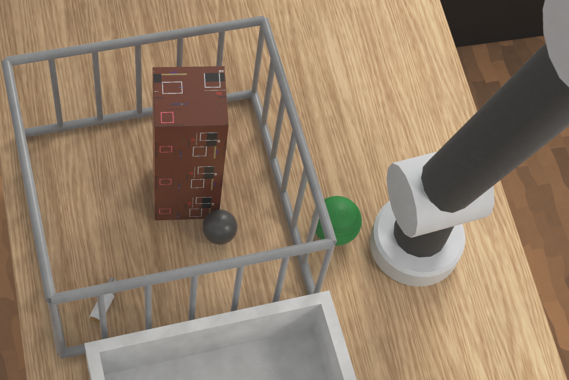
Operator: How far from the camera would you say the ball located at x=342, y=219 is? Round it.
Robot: 132 centimetres
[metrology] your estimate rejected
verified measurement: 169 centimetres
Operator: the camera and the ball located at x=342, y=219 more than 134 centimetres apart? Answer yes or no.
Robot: yes
